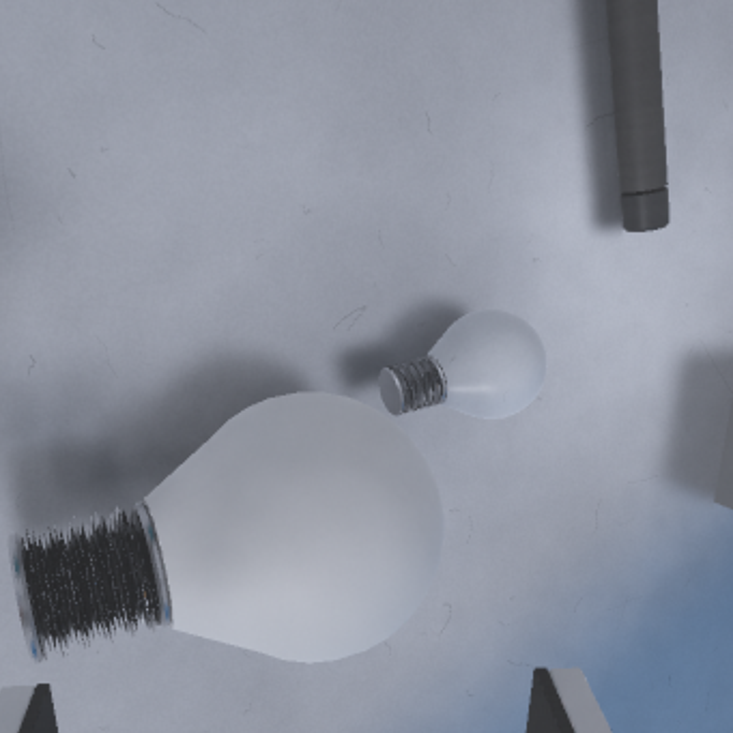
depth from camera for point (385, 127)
Point (385, 127) sits about 190 mm away.
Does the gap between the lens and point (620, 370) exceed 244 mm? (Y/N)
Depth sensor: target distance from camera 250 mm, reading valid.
Y
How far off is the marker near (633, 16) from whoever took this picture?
That's 216 mm.
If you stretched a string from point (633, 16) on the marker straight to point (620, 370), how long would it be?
Straight line: 98 mm.
